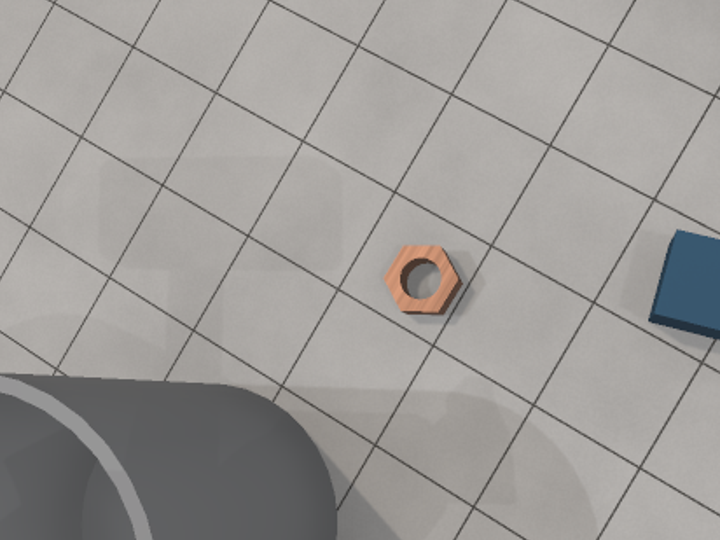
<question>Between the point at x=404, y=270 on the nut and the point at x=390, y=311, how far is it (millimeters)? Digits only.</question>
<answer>15</answer>
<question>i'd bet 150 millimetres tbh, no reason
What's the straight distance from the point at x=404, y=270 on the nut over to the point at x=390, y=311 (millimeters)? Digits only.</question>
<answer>15</answer>
